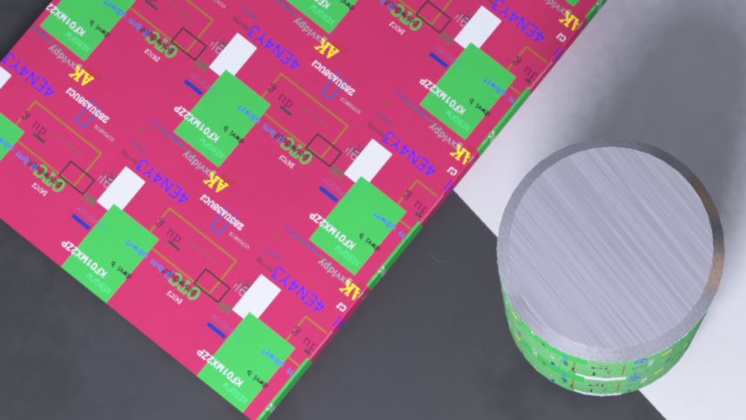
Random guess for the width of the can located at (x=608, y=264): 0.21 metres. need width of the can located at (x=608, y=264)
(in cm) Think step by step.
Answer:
Distance ~ 63.5 cm
Endpoints: (503, 213), (704, 314)
Size in pixels = sqrt((704 - 503)**2 + (314 - 213)**2) = 225 px
Focal length ~ 1970 px
Real size = distance * size in pixels / focal length = 63.5 * 225 / 1970 = 7.3 cm
